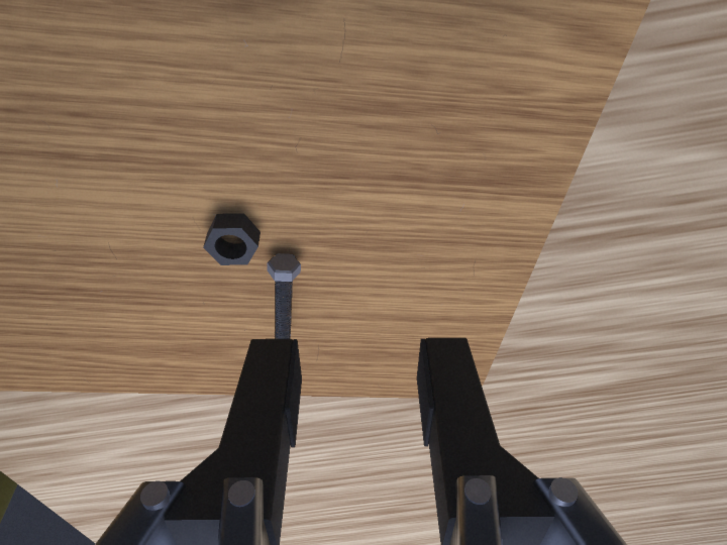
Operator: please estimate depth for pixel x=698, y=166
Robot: 21.3cm
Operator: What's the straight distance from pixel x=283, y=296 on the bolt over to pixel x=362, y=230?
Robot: 4.7cm
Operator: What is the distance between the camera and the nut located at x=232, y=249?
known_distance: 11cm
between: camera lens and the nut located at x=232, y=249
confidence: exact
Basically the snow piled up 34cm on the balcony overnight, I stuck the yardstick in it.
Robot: 11cm
